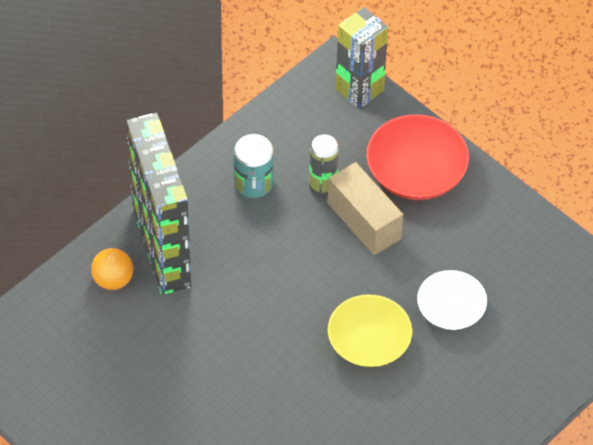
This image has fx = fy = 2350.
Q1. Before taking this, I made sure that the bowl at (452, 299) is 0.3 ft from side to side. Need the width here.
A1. 0.3 ft

